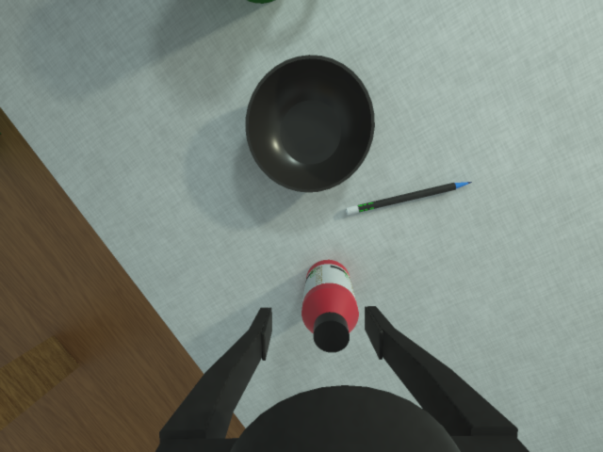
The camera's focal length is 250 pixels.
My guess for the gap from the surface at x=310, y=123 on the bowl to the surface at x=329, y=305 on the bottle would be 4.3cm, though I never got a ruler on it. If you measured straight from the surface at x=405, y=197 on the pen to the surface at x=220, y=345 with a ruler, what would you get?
Roughly 30.7cm.
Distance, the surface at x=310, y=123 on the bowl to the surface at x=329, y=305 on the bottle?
Roughly 18.8cm.
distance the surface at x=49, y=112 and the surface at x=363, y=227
Roughly 39.1cm.
